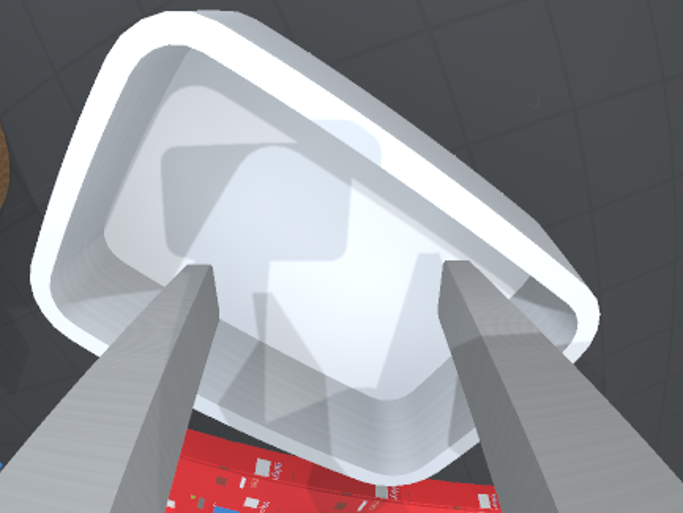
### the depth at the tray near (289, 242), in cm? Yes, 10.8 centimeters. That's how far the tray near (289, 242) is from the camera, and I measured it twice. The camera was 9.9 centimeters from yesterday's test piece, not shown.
10.8

